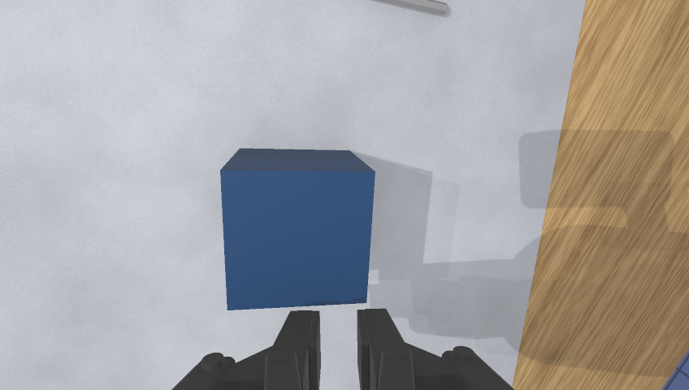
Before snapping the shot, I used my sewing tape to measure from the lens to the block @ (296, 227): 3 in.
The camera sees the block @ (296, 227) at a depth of 3 in.
